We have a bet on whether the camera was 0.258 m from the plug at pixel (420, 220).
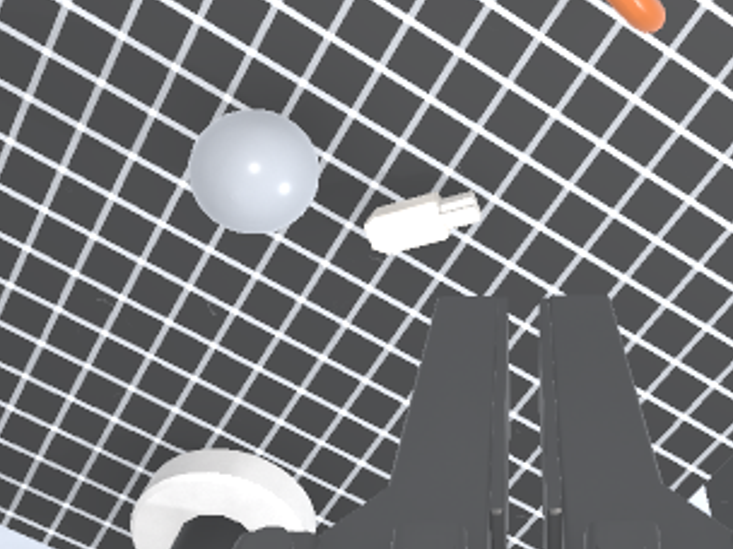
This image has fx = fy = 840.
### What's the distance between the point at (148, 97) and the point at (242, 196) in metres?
roughly 0.075 m

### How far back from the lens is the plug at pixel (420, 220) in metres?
roughly 0.35 m

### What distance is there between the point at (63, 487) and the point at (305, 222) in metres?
roughly 0.212 m

